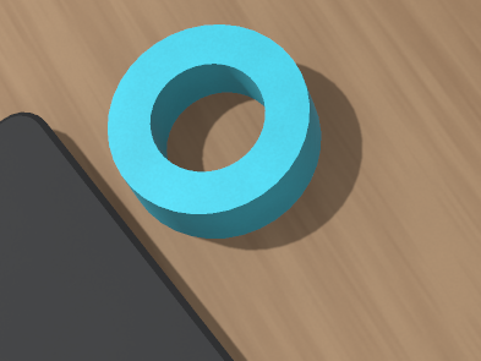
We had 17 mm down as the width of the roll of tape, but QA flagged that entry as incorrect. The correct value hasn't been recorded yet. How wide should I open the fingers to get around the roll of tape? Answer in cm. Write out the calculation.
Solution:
Distance ≈ 48.8 cm
Endpoints: (125, 180), (304, 83)
Apparent span = √((304 - 125)² + (180 - 83)²) = 204 px
Focal length ≈ 1810 px
Real span = distance × apparent span / focal length = 48.8 × 204 / 1810 = 5.5 cm
